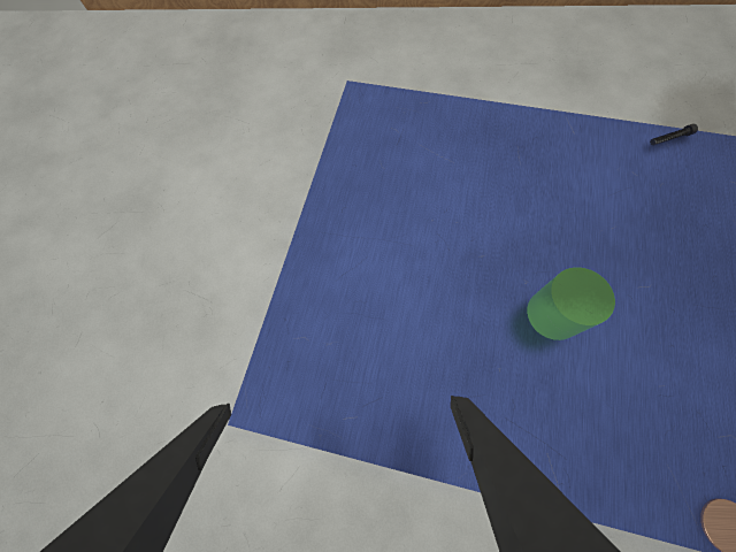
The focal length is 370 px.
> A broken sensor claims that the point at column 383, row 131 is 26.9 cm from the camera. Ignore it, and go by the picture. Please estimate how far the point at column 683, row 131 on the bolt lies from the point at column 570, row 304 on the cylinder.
19 cm
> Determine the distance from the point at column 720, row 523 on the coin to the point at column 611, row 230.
16.9 cm
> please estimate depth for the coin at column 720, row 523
18.7 cm
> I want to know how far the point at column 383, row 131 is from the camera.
29.1 cm
